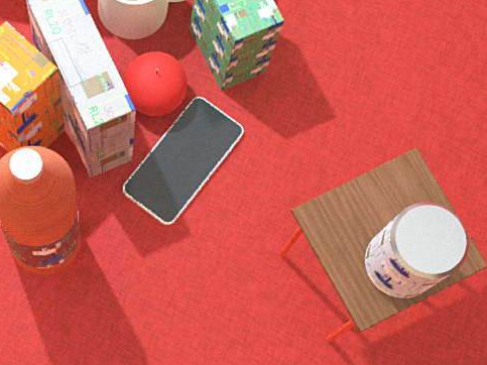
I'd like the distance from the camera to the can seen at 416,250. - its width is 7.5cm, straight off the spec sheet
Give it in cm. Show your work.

Actual span = 7.5 cm (your figure)
Edges: (394, 218), (437, 282)
Span in pixels = √((437 − 394)² + (282 − 218)²) = 77 px
Focal length ≈ 1070 px
Distance = focal length × actual span ÷ span in pixels = 1070 × 7.5 ÷ 77 = 104.2 cm
